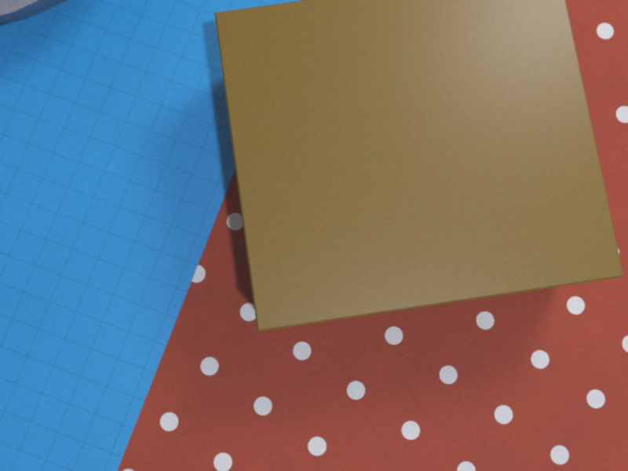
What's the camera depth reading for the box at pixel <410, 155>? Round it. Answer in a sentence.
In camera coordinates, the box at pixel <410, 155> has a depth of 26cm.
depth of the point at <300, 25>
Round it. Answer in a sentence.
Measured from the camera, the point at <300, 25> is 27cm away.
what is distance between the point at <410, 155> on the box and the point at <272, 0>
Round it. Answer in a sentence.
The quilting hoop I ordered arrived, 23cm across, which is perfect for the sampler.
The Euclidean distance from the point at <410, 155> on the box to the point at <272, 0> measures 14cm.
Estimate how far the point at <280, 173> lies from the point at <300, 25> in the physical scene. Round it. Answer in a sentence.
The vector from the point at <300, 25> to the point at <280, 173> has a length of 7cm.
